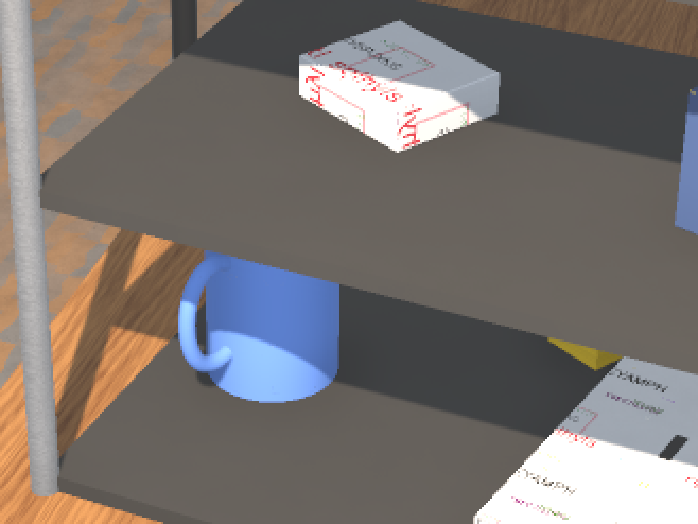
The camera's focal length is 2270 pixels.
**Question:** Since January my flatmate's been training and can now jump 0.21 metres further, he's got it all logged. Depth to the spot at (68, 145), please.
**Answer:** 3.4 metres.

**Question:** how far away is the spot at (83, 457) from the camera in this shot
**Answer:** 1.3 metres.

